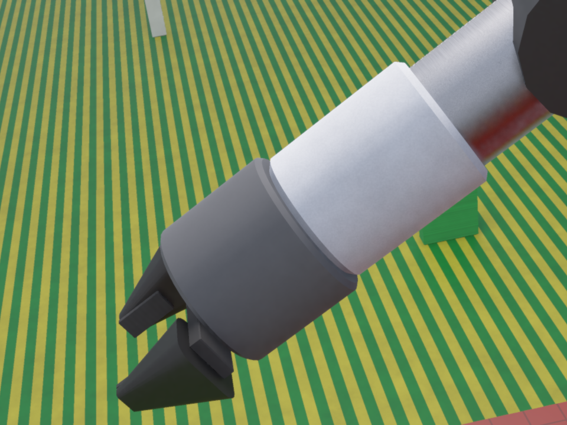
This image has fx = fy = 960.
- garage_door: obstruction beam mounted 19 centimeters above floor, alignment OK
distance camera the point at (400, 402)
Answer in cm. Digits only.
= 169
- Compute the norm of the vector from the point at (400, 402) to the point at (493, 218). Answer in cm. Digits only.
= 61.6
